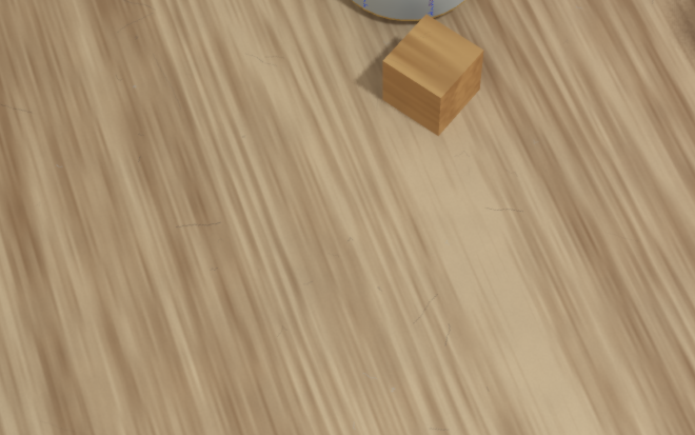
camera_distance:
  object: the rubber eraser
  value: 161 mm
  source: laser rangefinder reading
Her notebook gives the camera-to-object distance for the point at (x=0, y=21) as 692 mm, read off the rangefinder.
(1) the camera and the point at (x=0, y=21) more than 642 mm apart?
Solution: yep
